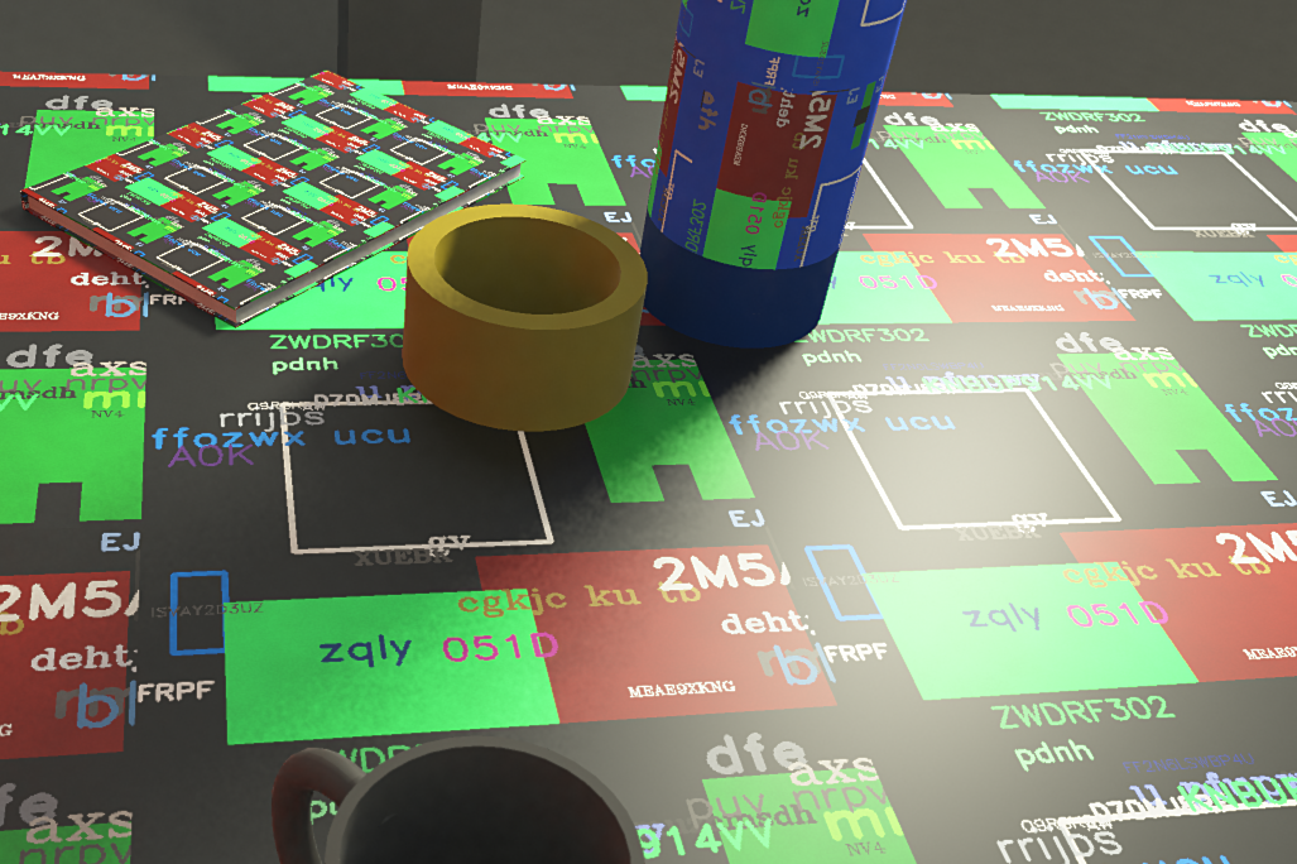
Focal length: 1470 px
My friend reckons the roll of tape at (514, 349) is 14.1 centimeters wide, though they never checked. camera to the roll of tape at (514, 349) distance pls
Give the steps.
Real size ≈ 9.4 cm
Endpoints: (404, 311), (640, 323)
Apparent size = √((640 − 404)² + (323 − 311)²) = 236 px
Distance from the camera = focal length × real size ÷ apparent size = 1470 × 9.4 ÷ 236 = 58.6 cm
